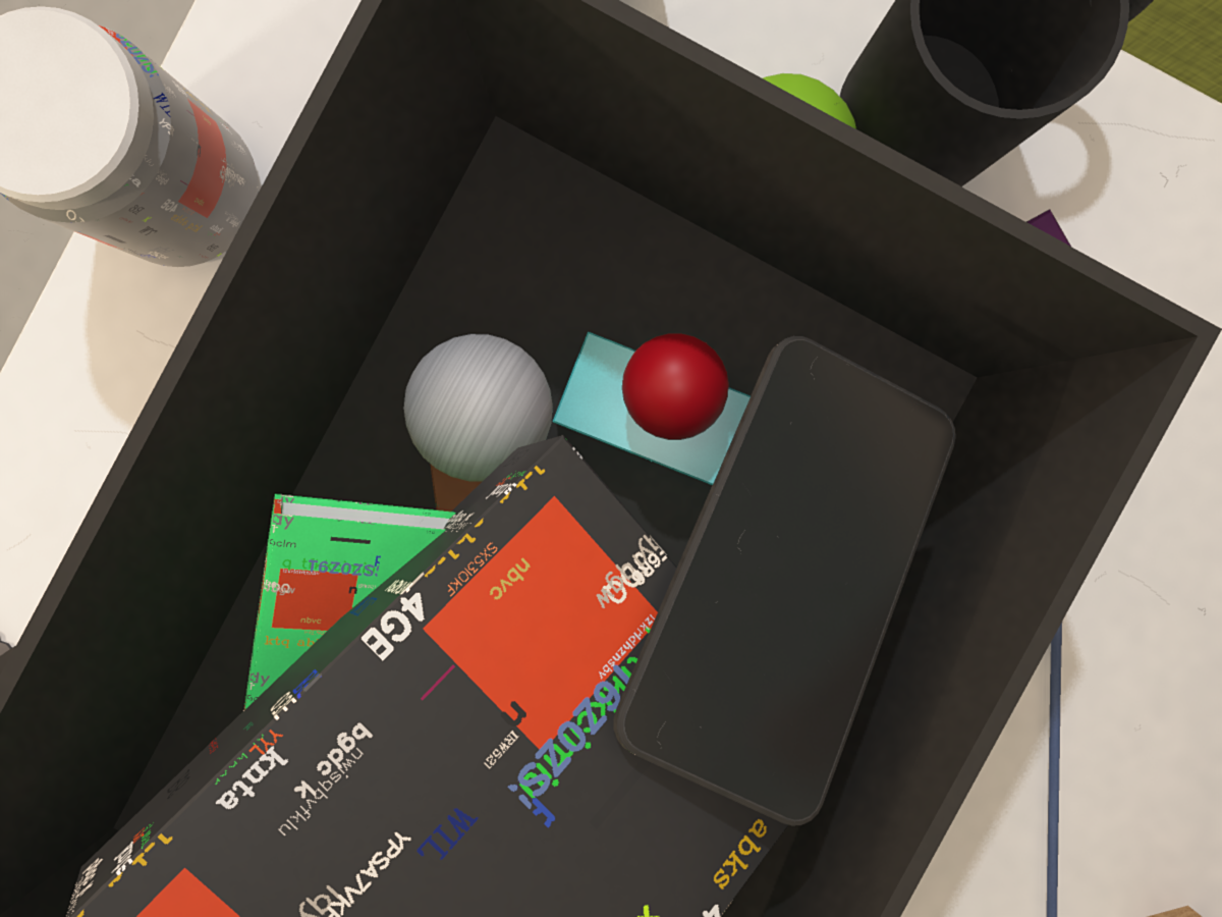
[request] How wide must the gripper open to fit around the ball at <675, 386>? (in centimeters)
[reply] 4.1 cm
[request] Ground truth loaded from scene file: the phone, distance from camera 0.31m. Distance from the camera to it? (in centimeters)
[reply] 31 cm
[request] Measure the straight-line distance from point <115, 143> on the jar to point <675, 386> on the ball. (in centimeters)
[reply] 21.5 cm
